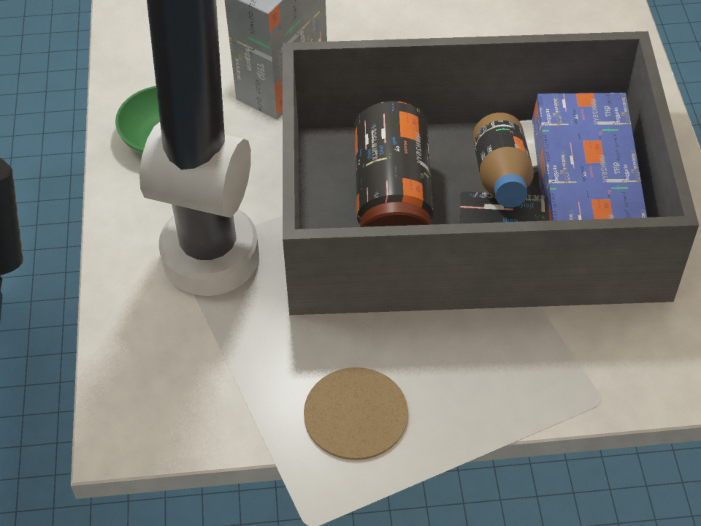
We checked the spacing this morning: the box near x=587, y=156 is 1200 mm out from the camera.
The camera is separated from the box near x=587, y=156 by 1200 mm.
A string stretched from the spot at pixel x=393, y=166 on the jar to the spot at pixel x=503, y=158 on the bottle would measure 104 mm.
